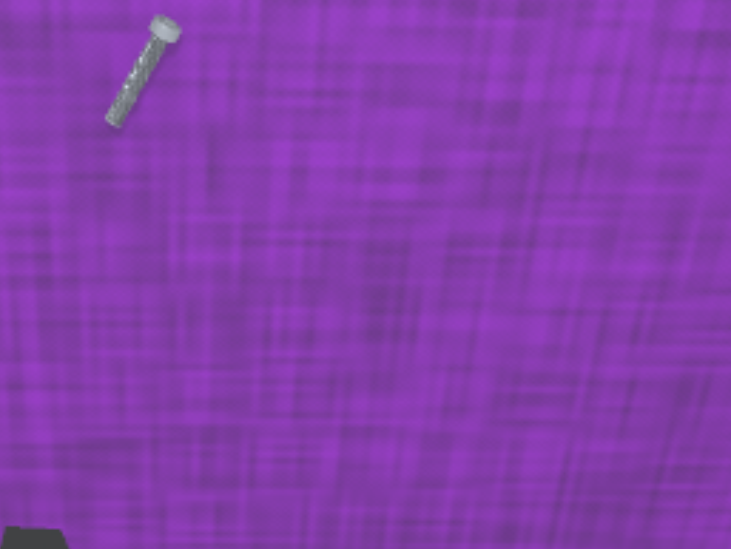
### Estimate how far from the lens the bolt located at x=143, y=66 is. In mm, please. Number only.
194

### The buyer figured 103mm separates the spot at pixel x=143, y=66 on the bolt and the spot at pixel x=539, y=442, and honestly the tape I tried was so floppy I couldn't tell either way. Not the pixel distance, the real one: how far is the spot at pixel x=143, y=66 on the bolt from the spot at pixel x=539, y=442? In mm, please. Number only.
106

